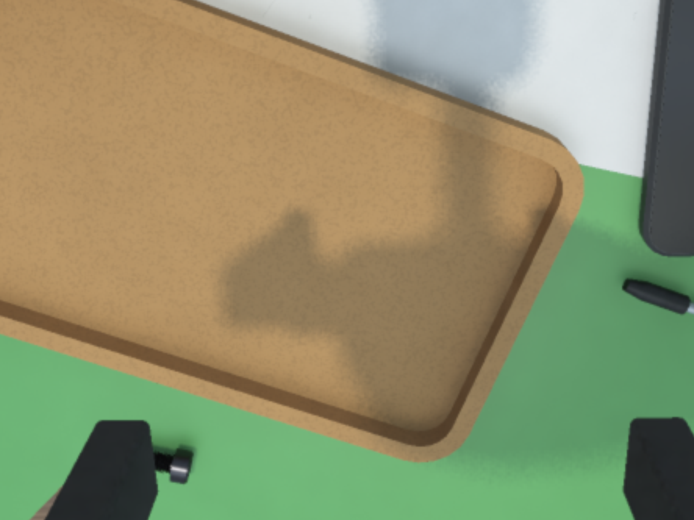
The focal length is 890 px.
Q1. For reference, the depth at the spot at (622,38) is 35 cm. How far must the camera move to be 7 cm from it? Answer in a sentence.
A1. That comes to 28 cm.

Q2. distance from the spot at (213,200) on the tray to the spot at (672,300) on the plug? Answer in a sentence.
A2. The segment joining the spot at (213,200) on the tray and the spot at (672,300) on the plug has a length of 20.4 cm.

